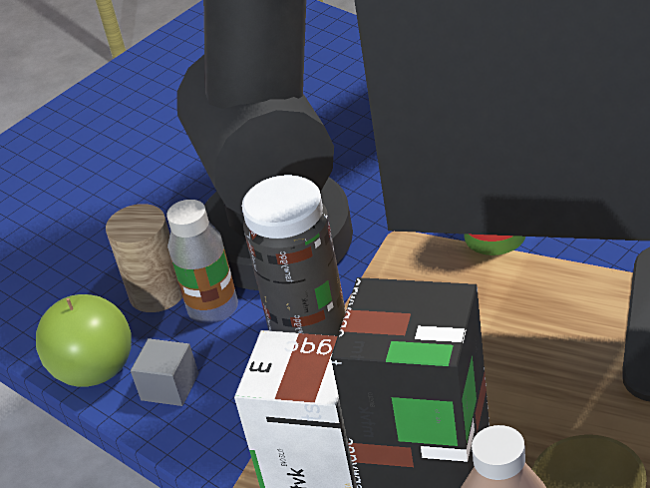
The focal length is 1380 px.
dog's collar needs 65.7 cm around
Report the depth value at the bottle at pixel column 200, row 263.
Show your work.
True size ~ 10.4 cm
Edge pixels: (182, 200), (217, 321)
Apparent size = sqrt((217 - 182)**2 + (321 - 200)**2) = 126 px
Distance = focal length * true size / apparent size = 1380 * 10.4 / 126 = 113.9 cm
